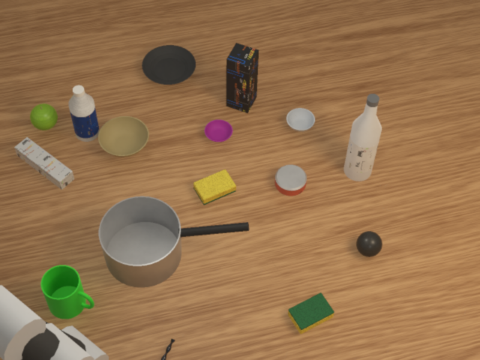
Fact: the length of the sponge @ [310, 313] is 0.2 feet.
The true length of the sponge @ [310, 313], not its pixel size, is 0.2 feet.
